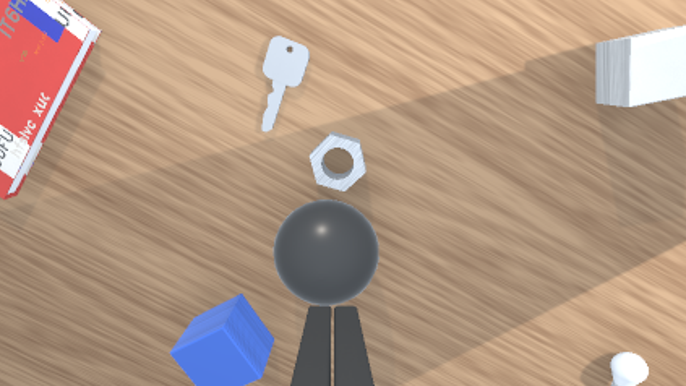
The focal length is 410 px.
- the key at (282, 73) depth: 261 millimetres.
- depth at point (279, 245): 240 millimetres.
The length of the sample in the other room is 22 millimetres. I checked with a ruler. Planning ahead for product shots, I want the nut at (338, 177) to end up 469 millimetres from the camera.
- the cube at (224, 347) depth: 267 millimetres.
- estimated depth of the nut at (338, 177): 269 millimetres.
